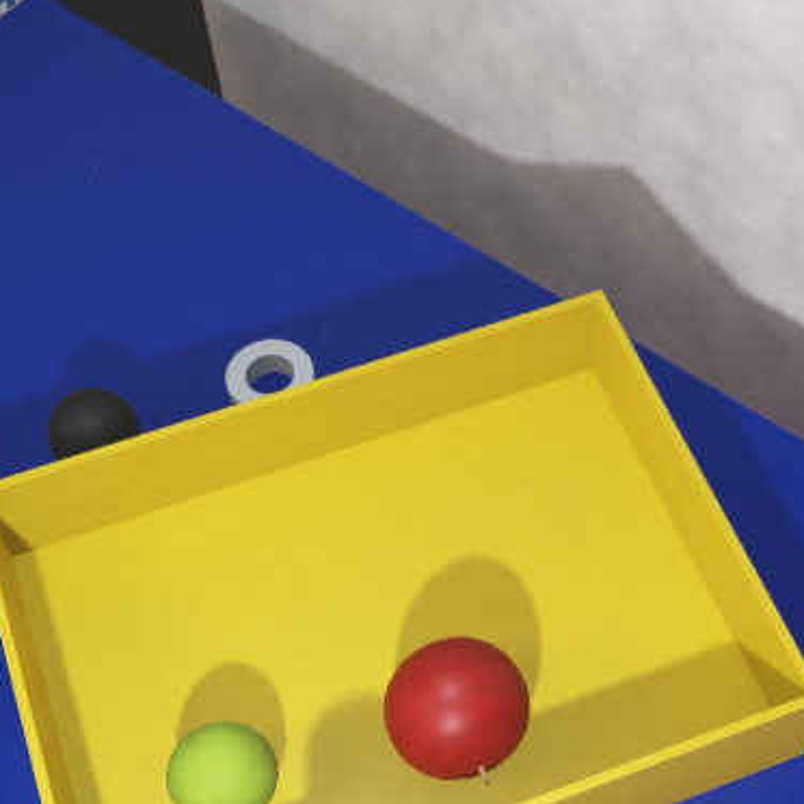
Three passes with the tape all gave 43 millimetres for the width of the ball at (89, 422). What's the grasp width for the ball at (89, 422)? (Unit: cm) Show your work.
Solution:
True size = 4.3 cm (from the question)
So the width is 4.3 cm.
